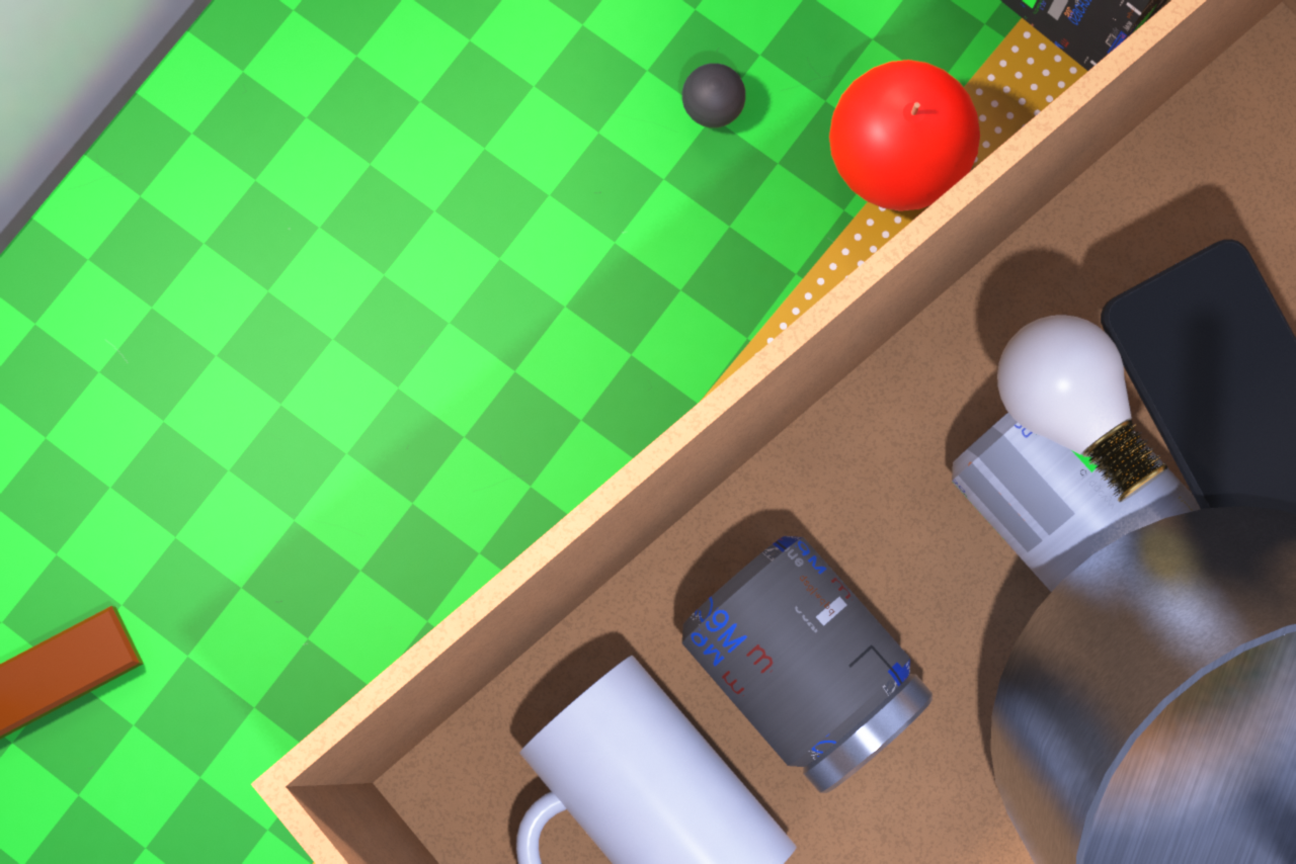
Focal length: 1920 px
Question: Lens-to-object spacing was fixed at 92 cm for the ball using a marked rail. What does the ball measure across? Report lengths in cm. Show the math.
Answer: Depth = 92.0 cm (given)
Opposite edges: (691, 118), (736, 73)
Apparent span = √((736 - 691)² + (118 - 73)²) = 64 px
Physical span = depth · apparent span / focal length = 92.0 · 64 / 1920 = 3.1 cm
